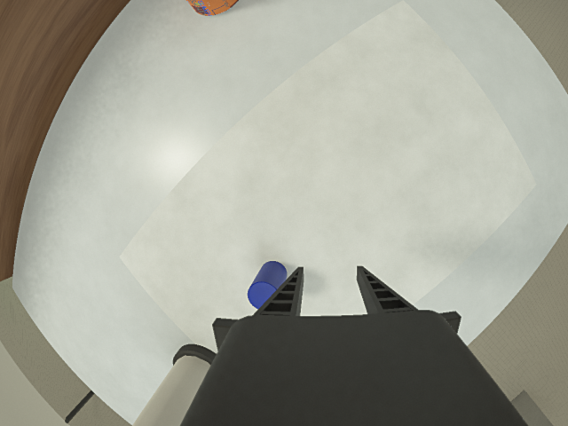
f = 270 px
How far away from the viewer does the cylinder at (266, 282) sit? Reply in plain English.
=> Roughly 256mm from the viewpoint.
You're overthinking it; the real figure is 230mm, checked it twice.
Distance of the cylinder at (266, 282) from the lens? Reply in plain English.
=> 230mm from the camera.
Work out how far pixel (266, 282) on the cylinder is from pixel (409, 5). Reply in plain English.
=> I get 344mm.
